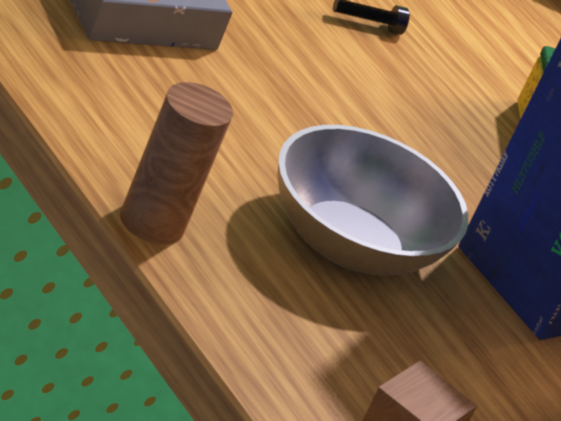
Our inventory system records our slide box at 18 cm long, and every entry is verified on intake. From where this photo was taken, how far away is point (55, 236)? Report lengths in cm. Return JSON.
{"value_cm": 203.6}
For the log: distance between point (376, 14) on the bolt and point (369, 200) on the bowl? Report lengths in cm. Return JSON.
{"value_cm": 16.9}
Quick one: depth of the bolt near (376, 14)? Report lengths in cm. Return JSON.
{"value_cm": 140.5}
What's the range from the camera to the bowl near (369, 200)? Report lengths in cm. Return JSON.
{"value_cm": 126.8}
